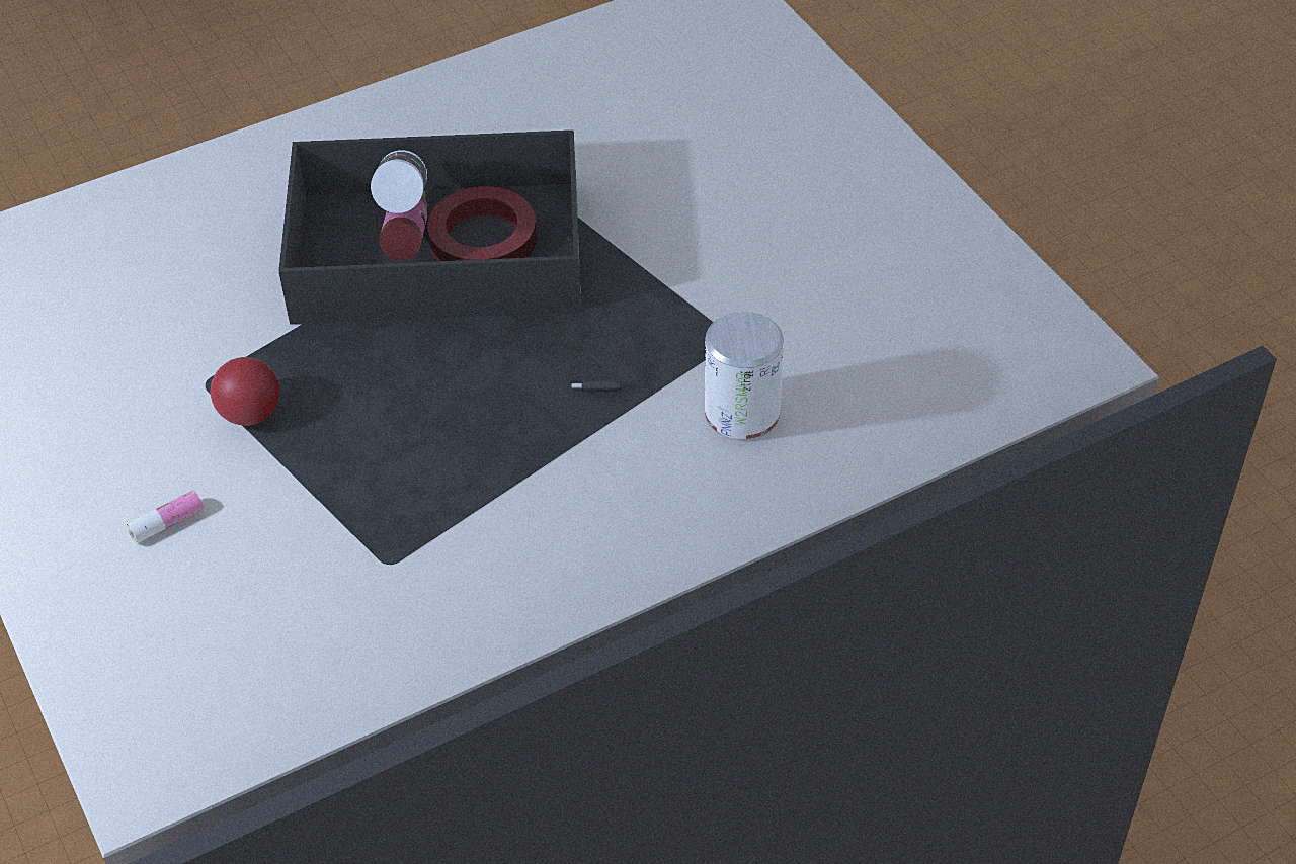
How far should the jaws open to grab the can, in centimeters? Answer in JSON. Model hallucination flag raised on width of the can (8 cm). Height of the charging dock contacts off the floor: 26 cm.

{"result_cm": 7}

